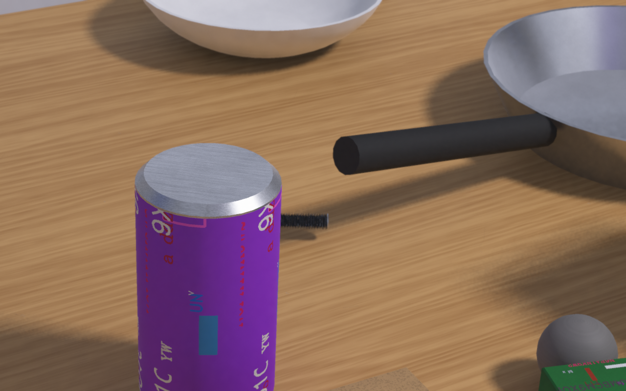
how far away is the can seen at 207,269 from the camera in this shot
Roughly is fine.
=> 24 in.
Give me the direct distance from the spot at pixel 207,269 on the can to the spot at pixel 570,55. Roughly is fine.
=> 20 in.
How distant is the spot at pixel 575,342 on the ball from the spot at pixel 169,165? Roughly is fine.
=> 8 in.
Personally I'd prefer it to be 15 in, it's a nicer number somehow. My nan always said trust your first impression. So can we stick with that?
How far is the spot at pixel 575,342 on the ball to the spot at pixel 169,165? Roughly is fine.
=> 8 in.
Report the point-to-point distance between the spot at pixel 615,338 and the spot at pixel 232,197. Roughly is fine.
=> 10 in.
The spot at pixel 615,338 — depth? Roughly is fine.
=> 29 in.
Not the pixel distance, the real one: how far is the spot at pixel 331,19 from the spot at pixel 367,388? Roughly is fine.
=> 21 in.
